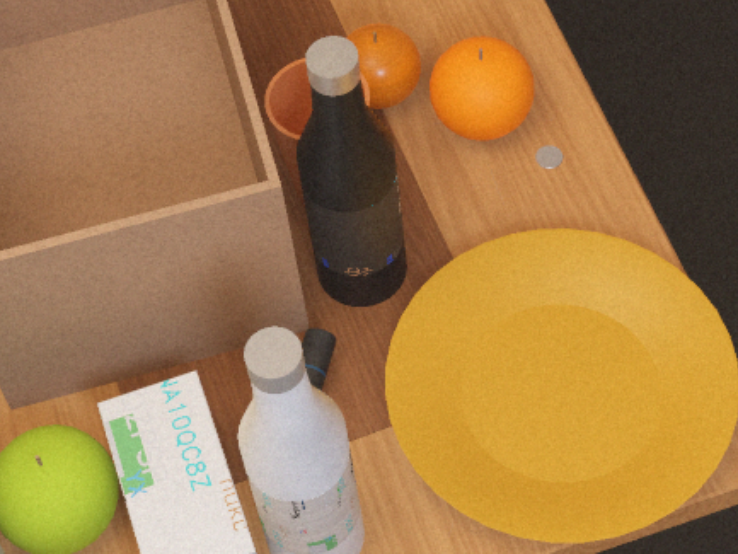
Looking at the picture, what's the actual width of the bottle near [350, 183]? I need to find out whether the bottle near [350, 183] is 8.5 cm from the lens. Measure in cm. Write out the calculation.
Distance from the camera ≈ 113.3 cm
Endpoints: (300, 176), (395, 166)
Span in the image = sqrt((395 - 300)^2 + (176 - 166)^2) = 96 px
Focal length ≈ 1890 px
True span = distance from the camera * span in the image / focal length = 113.3 * 96 / 1890 = 5.8 cm
